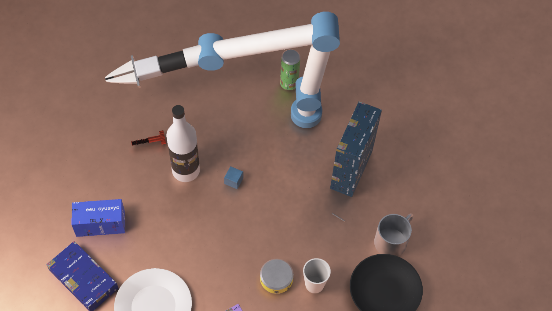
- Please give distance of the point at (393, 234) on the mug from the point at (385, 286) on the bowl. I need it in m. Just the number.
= 0.15
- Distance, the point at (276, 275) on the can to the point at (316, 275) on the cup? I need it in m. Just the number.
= 0.1
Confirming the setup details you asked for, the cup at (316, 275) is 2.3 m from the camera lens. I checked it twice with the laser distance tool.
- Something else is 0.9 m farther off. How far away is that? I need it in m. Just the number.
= 3.2
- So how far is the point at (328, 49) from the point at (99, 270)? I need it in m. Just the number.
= 0.8
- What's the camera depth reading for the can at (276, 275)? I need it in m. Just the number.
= 2.27
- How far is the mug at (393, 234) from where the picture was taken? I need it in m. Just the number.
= 2.37
